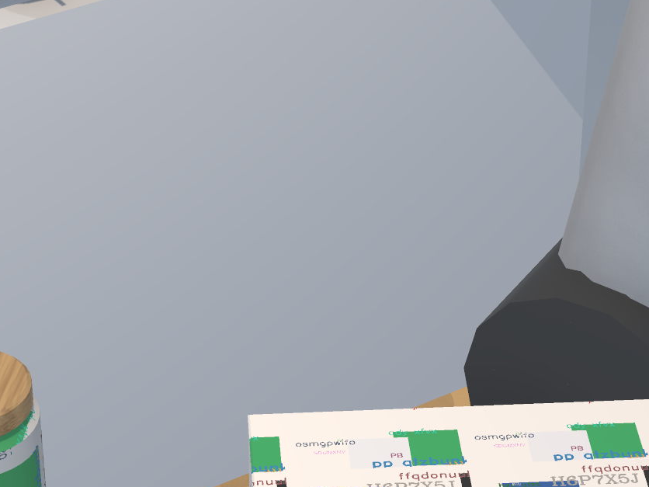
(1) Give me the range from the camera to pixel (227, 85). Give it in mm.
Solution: 1198
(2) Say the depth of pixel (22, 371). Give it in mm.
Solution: 1045
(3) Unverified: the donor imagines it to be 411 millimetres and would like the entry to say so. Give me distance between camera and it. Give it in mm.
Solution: 1045
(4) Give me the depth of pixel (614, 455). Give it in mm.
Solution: 862
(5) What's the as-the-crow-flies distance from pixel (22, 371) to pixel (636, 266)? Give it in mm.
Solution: 287
